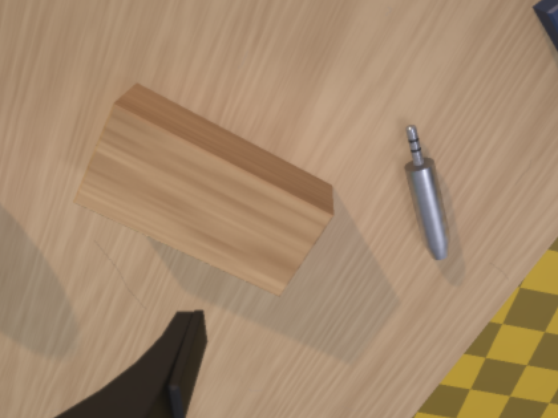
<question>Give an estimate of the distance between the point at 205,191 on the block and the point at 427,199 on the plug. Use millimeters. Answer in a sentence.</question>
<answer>It comes to 73 millimetres.</answer>
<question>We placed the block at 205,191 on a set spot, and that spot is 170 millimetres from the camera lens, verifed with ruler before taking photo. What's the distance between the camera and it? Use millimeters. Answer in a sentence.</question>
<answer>The stated value is 170 millimetres.</answer>
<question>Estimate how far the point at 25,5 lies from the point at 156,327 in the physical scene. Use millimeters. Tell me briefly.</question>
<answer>Straight line: 125 millimetres.</answer>
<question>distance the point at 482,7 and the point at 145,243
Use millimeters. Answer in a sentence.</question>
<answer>I get 141 millimetres.</answer>
